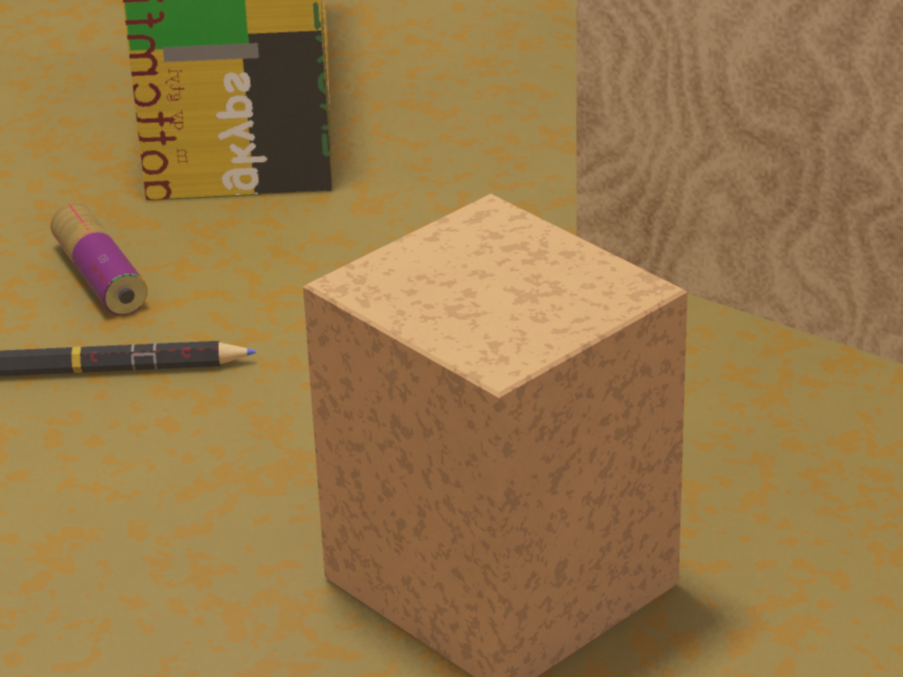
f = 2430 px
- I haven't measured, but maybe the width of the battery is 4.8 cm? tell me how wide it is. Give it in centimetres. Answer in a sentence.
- For the battery, the width is 1.4 cm.
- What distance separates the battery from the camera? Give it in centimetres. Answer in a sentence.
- Seen from the camera, the battery lies at a depth of 74.5 cm.
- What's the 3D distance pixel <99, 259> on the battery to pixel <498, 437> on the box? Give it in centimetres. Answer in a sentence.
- Between pixel <99, 259> on the battery and pixel <498, 437> on the box, the distance is 23.6 cm.
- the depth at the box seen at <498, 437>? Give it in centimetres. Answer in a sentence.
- The box seen at <498, 437> has a depth from the camera of 55.3 cm.
